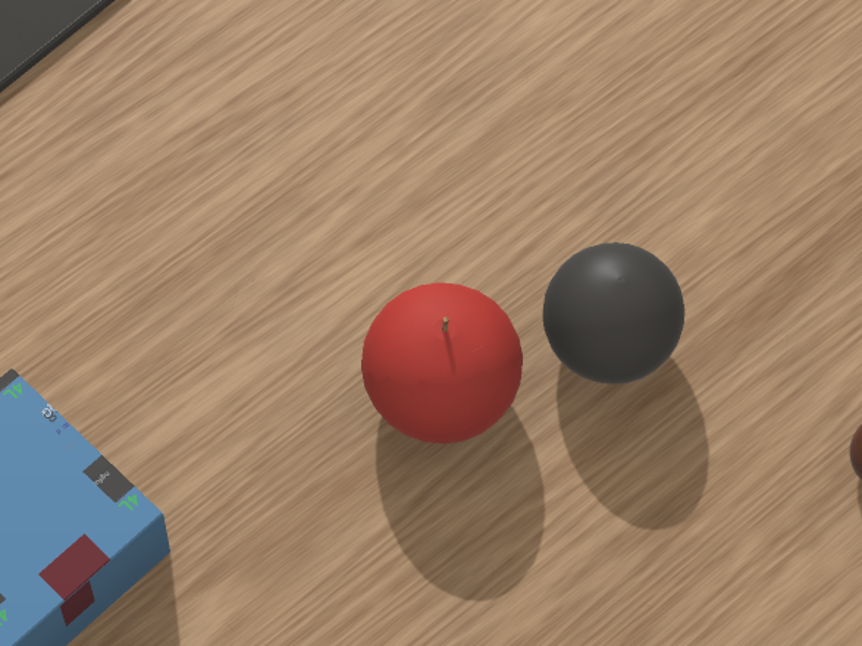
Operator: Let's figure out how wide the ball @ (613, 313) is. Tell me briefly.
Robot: About 2.6 inches across.
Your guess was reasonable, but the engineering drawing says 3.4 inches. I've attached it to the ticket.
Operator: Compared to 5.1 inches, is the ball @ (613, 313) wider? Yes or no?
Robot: No
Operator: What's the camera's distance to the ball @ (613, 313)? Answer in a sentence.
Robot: The depth is 56.2 inches.
